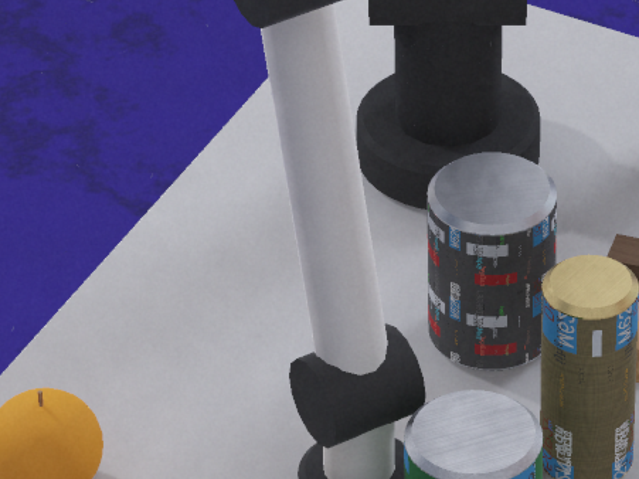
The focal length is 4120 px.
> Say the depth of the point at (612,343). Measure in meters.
2.24 m
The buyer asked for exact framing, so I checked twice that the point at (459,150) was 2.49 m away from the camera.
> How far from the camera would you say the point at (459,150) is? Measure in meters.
2.49 m
